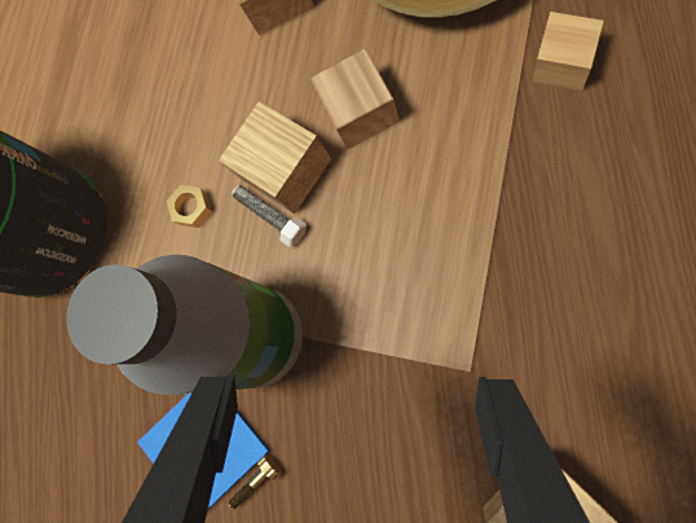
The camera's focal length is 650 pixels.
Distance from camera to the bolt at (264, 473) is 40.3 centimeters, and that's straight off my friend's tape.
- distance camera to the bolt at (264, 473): 40.3 centimeters
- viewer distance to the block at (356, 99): 40.4 centimeters
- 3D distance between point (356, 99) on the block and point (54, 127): 24.3 centimeters
